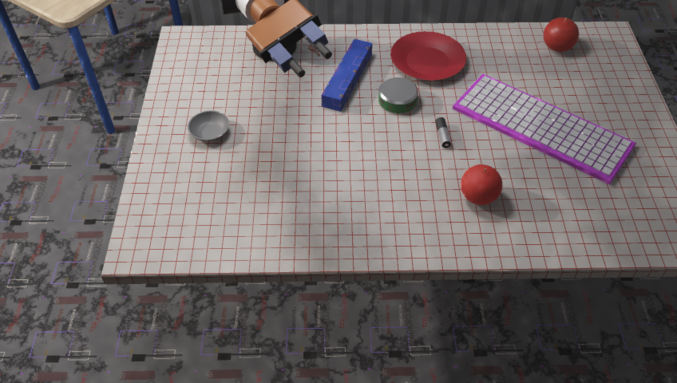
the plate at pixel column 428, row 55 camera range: 1.58 meters.
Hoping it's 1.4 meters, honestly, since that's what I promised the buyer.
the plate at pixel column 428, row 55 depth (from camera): 1.58 meters.
